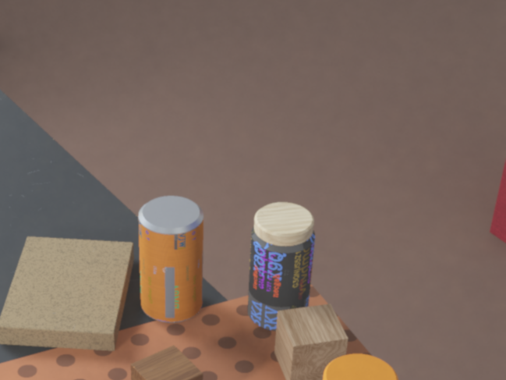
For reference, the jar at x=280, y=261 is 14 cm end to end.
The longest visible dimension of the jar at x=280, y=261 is 14 cm.
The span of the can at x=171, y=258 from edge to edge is 8 cm.
